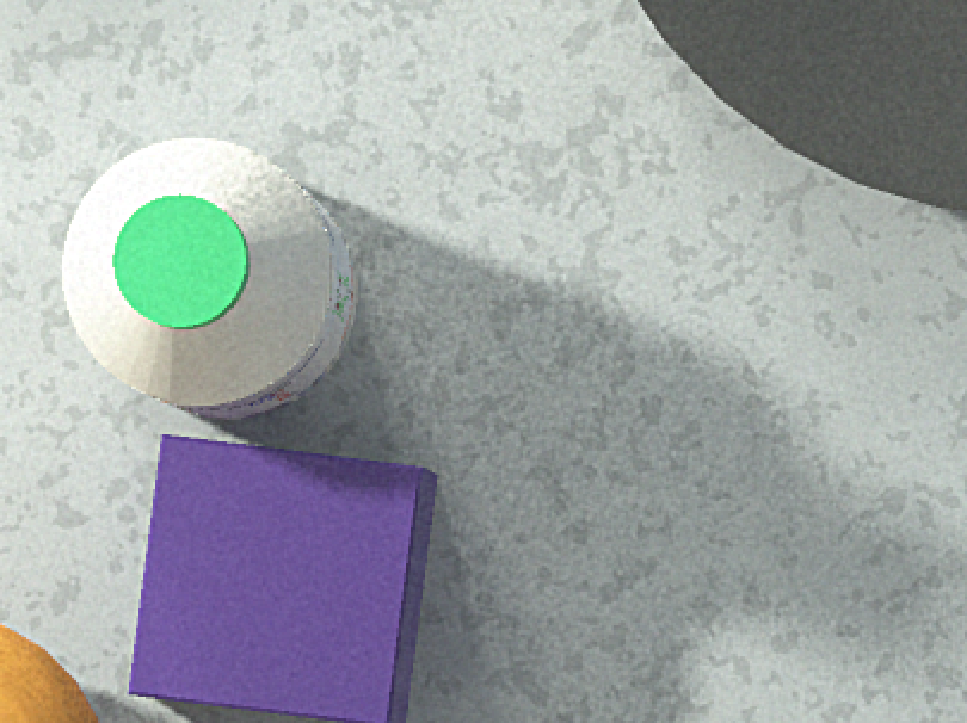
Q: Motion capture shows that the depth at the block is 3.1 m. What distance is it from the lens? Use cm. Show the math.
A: Depth: about 310.0 cm (as stated)
Answer: 310.0 cm
